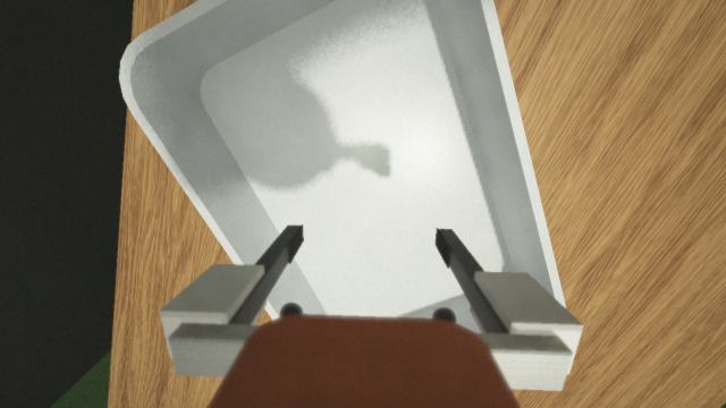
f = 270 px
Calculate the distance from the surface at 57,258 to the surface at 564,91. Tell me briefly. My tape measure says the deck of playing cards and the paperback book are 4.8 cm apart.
Roughly 85.5 cm.
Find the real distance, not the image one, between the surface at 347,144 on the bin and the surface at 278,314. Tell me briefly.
Estimated: 14.1 cm.
